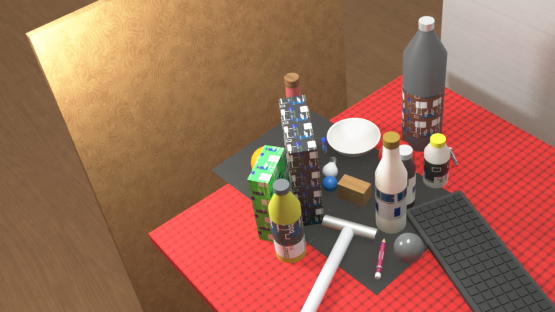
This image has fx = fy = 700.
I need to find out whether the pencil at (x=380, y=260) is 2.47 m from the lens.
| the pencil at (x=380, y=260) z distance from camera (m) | 1.32 |
